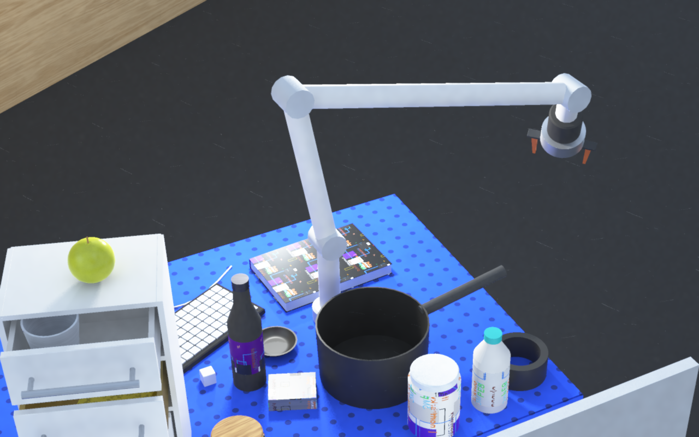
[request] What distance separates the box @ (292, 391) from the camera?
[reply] 210 centimeters, roughly.
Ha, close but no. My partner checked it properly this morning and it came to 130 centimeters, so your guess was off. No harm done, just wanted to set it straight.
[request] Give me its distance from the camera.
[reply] It's 130 centimeters away.
